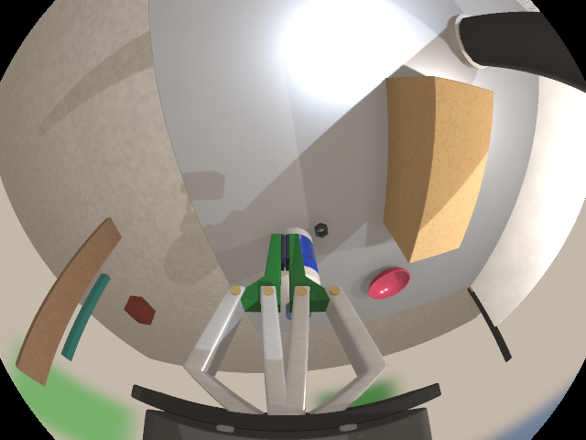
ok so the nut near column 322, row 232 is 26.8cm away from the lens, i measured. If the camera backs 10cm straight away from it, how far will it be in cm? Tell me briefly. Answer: Going by the figure you gave, it's 36.8cm.
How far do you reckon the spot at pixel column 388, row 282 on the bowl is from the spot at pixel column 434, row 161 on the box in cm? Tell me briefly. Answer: I get 28.4cm.
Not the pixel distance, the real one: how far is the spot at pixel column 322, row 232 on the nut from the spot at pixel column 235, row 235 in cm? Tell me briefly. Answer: Straight line: 11.8cm.
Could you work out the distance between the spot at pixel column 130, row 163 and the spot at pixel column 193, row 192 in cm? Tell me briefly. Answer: Straight line: 99.3cm.
